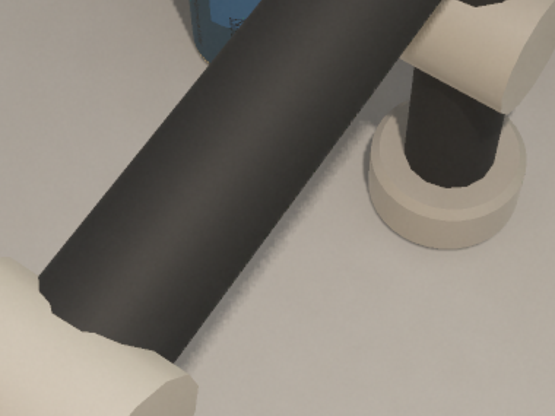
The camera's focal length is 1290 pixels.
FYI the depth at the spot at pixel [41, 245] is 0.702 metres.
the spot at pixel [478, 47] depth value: 0.563 metres
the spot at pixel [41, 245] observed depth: 0.702 metres
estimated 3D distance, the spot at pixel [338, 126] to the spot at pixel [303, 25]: 0.034 metres
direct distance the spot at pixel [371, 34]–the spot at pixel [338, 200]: 0.3 metres
